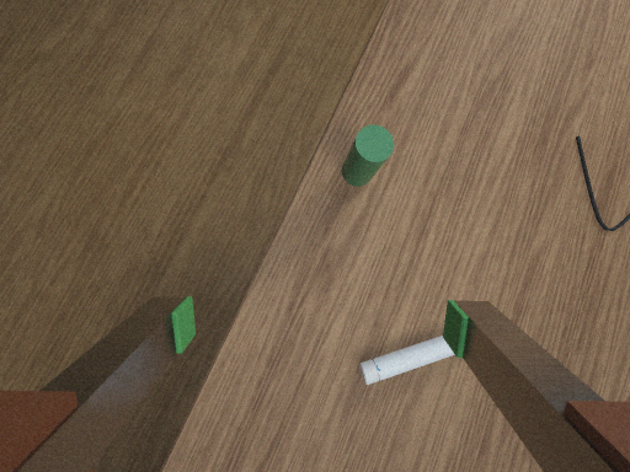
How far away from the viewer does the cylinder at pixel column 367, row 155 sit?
8.3 inches.
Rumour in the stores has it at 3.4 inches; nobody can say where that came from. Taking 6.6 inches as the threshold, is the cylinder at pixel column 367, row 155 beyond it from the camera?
Yes.
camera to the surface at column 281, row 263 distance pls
9.8 inches.
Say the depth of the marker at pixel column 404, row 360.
9.1 inches.
